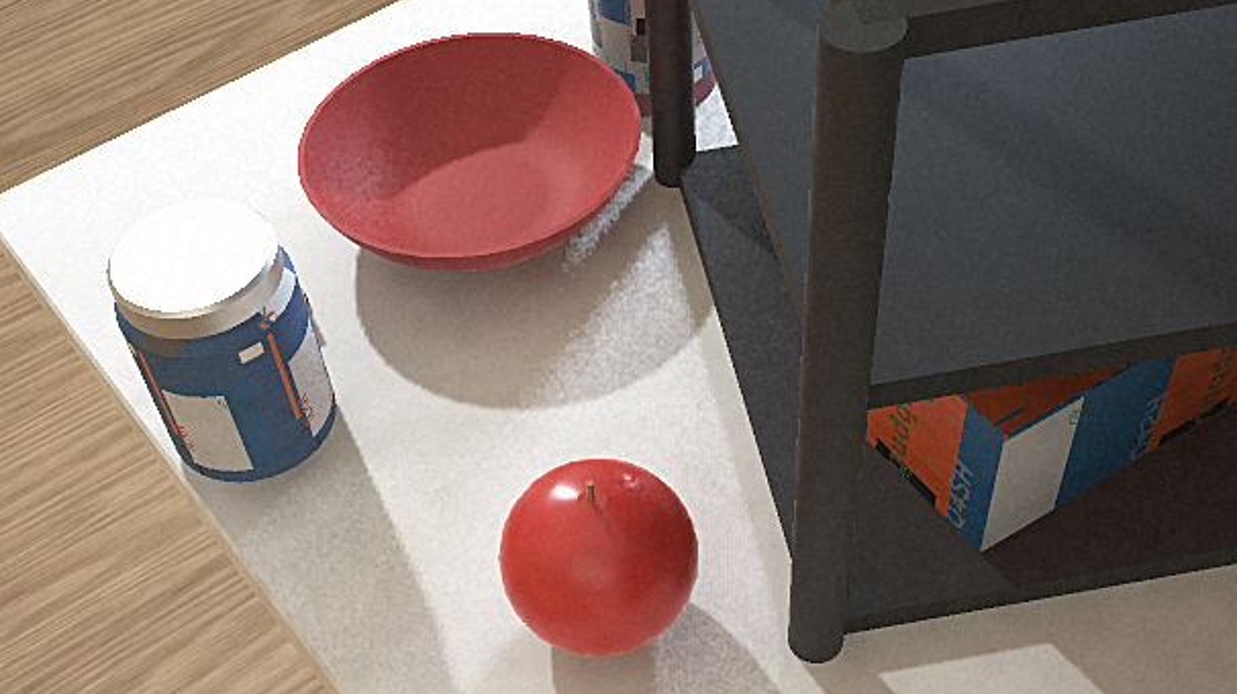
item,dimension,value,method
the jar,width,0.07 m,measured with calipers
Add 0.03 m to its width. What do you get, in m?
Going by the figure you gave, it's 0.1 m.
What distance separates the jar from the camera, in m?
That's 0.58 m.
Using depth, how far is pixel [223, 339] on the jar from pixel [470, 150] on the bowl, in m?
I get 0.23 m.
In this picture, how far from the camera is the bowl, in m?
The depth is 0.77 m.
